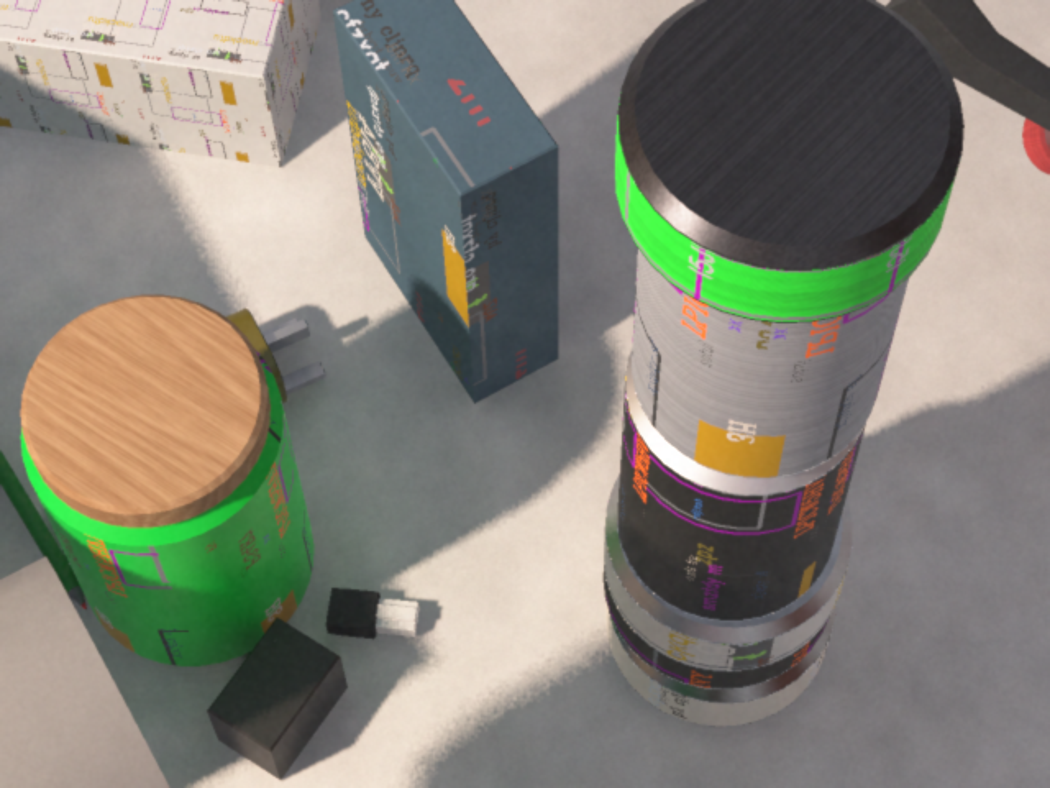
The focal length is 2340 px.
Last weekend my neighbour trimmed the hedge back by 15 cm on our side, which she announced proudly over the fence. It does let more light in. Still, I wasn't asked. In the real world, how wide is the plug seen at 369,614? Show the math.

Distance ≈ 88.8 cm
Edge pixels: (370, 637), (375, 591)
Size in pixels = √((375 − 370)² + (637 − 591)²) = 46 px
Actual size = distance × size in pixels / focal length = 88.8 × 46 / 2340 = 1.7 cm
